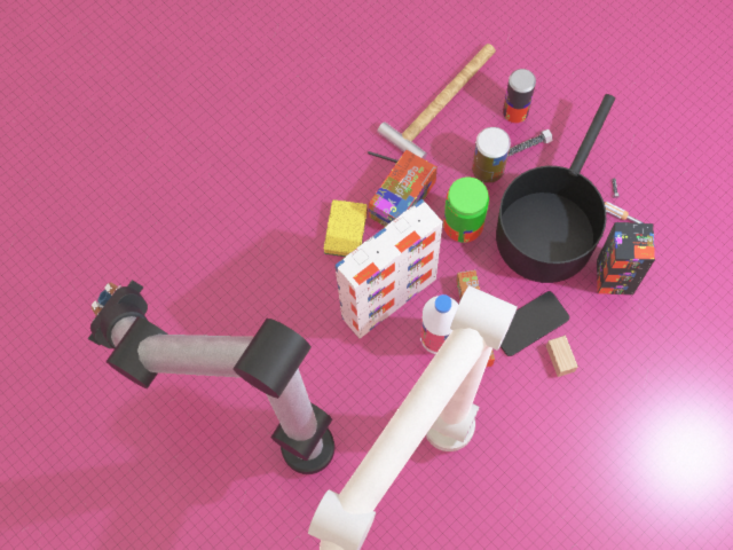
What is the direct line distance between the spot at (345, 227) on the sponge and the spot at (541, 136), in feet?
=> approx. 1.4 ft
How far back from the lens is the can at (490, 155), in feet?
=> approx. 6.9 ft
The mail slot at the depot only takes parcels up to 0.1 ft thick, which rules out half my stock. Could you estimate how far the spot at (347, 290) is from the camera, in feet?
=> approx. 6.3 ft
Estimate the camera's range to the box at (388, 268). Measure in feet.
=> approx. 6.2 ft
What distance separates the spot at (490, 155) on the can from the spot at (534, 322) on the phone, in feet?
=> approx. 1.1 ft
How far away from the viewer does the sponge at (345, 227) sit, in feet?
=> approx. 7.1 ft
